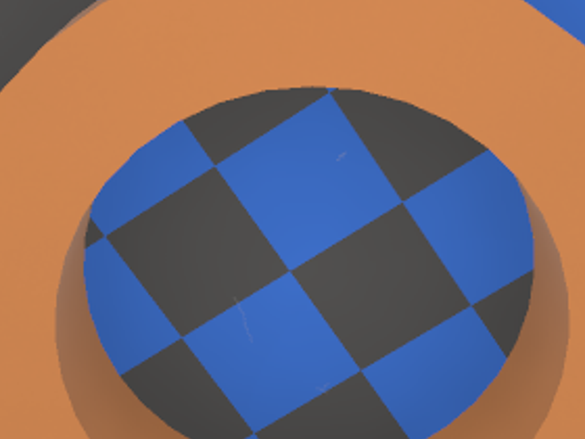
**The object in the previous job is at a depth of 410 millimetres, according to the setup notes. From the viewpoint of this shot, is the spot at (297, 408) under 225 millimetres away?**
Yes.

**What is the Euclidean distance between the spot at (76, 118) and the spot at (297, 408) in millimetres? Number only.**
71

